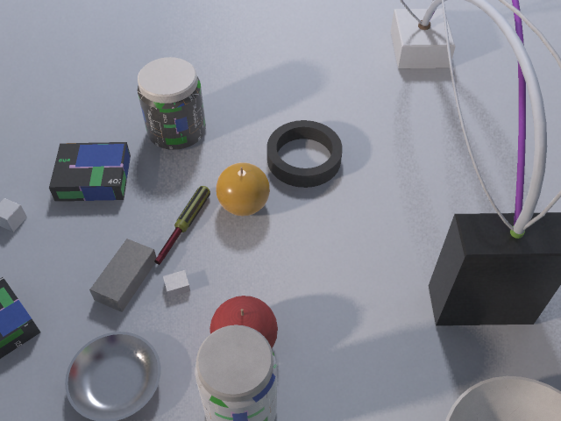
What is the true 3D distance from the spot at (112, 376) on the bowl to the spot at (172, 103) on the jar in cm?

34.6 centimeters

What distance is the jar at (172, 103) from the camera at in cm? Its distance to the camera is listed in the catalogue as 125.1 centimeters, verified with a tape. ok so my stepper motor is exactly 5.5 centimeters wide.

125.1 centimeters

